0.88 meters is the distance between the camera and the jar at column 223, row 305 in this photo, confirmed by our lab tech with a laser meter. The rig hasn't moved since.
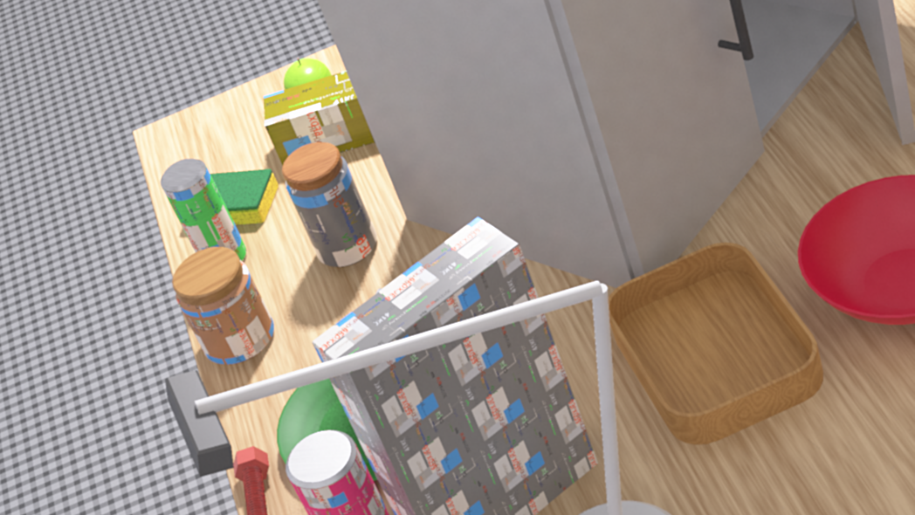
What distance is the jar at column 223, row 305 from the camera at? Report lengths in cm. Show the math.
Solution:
Depth = 88.0 cm (from the question)
There's nothing to calculate: the depth is 88.0 cm.
